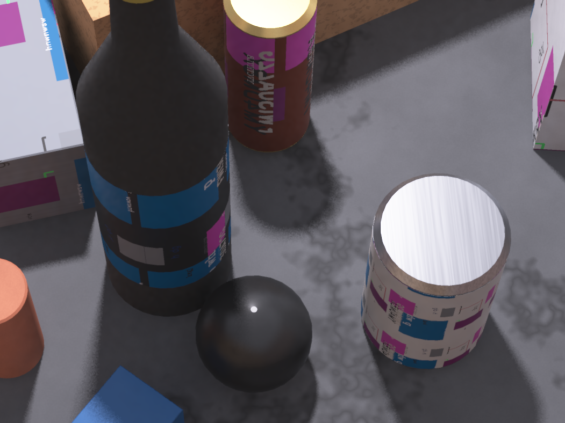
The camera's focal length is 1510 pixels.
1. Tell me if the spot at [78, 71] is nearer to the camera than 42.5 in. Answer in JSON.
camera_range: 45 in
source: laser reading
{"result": false}
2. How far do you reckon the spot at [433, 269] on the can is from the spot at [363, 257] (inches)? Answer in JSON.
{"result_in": 5.9}
